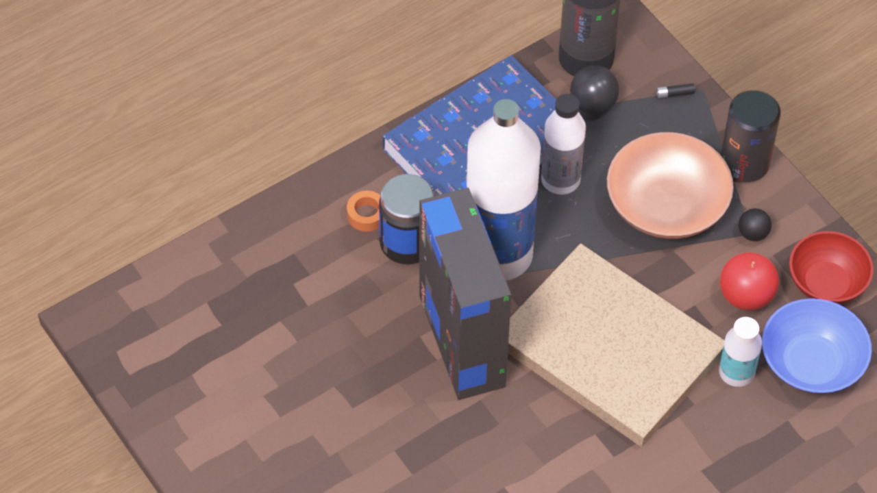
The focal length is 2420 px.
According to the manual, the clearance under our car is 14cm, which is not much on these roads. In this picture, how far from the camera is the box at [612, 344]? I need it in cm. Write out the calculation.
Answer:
Actual size ≈ 23.6 cm
Endpoints: (536, 290), (686, 396)
Size in the image = sqrt((686 - 536)^2 + (396 - 290)^2) = 184 px
Distance from the camera = focal length * actual size / size in the image = 2420 * 23.6 / 184 = 310.4 cm
